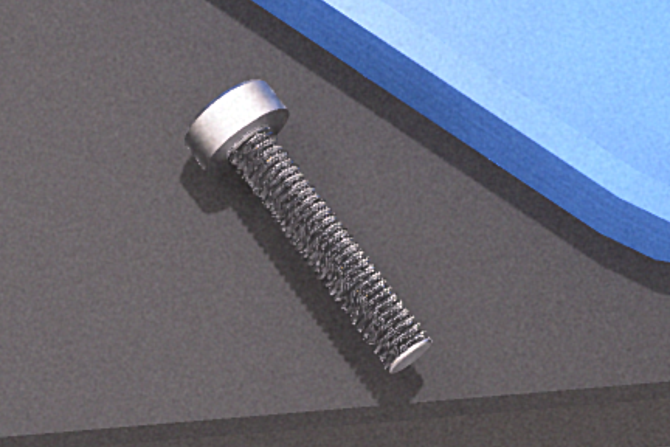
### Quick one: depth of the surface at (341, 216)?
37.3 cm

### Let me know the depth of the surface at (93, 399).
35.7 cm

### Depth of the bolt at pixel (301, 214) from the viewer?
36.1 cm

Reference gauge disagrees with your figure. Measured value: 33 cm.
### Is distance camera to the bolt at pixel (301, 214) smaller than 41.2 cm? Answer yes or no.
yes

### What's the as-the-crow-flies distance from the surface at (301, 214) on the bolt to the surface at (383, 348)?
2.1 cm

